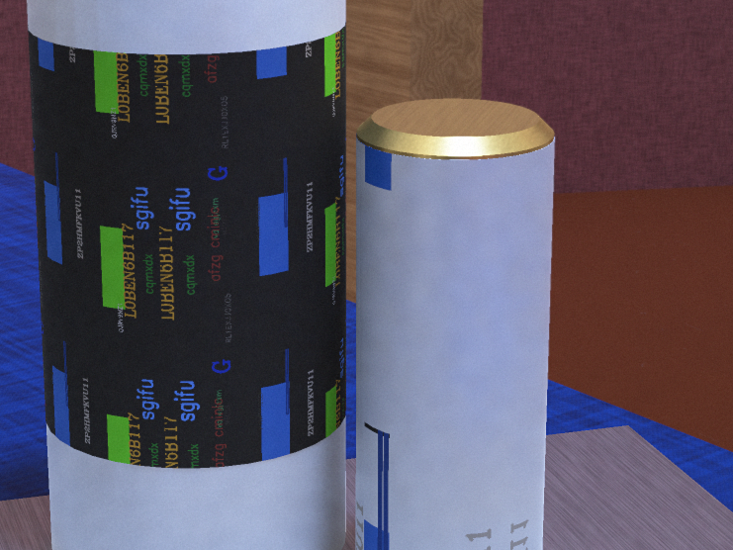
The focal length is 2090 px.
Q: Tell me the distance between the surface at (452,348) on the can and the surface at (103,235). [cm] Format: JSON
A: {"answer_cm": 9.8}
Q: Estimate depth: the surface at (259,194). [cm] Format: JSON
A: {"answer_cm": 55.3}
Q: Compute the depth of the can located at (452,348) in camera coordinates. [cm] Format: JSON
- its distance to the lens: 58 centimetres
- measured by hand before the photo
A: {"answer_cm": 58}
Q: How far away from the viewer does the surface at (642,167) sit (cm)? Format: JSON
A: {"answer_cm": 348.2}
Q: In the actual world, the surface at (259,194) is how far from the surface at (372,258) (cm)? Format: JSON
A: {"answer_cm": 3.6}
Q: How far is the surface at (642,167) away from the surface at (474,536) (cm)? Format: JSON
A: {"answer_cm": 292.6}
